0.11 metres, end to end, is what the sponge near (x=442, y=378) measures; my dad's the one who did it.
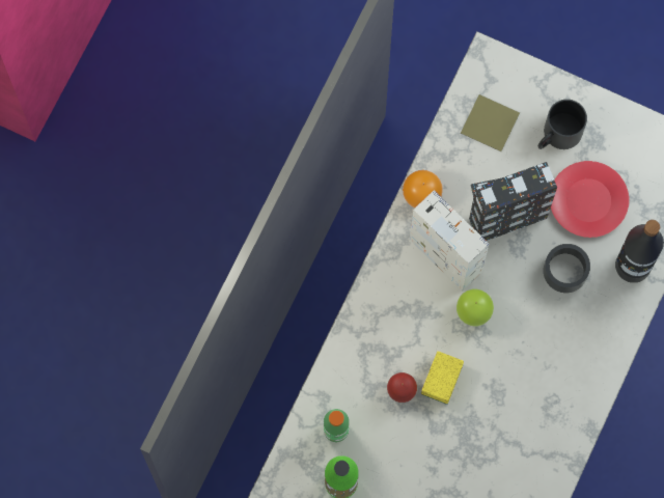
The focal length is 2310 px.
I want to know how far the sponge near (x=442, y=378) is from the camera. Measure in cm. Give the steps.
Physical size = 11.0 cm (given)
Endpoints: (434, 398), (450, 355)
Apparent size = √((450 − 434)² + (398 − 355)²) = 46 px
Depth = focal length × physical size / apparent size = 2310 × 11.0 / 46 = 552.4 cm
